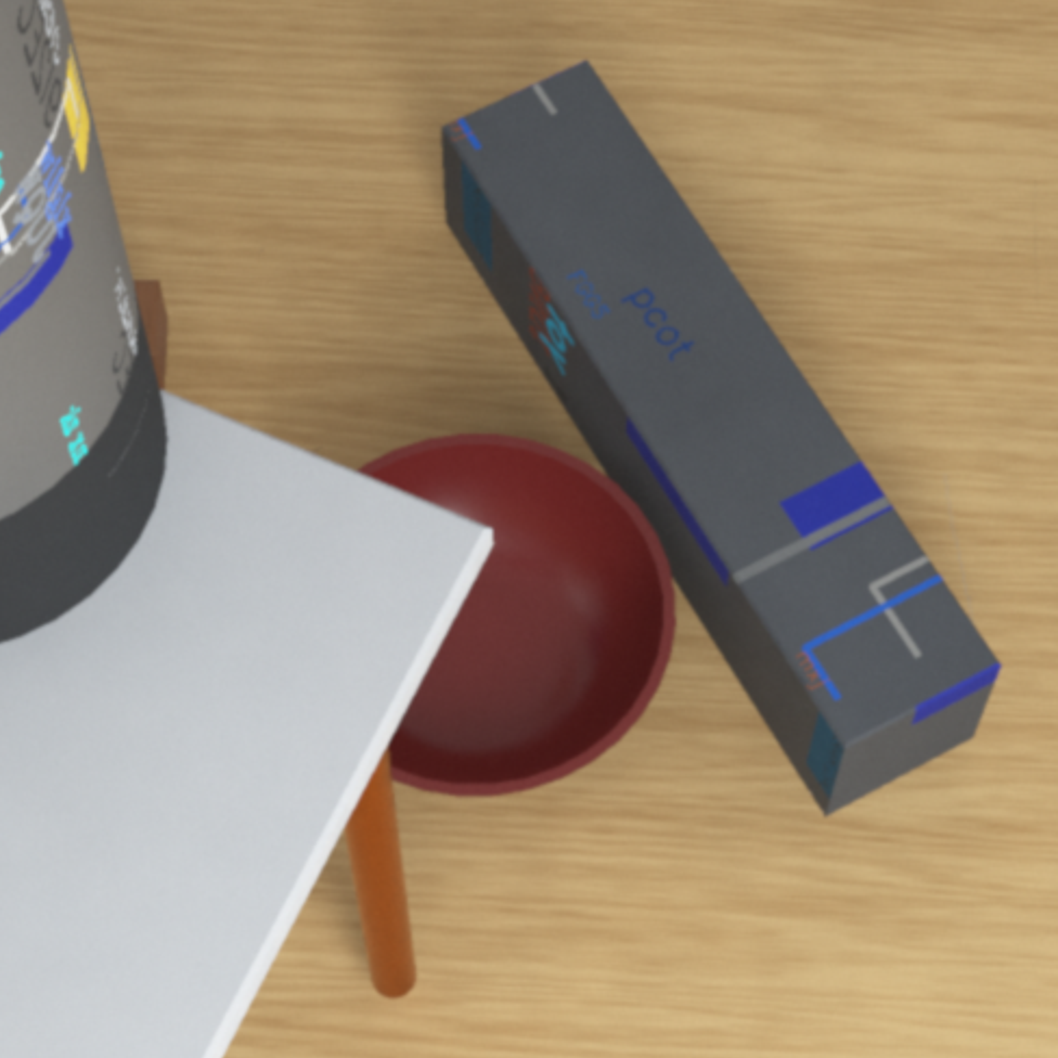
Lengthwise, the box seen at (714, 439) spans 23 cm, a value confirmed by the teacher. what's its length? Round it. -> 23 cm
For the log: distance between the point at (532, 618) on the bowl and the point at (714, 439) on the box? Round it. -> 8 cm
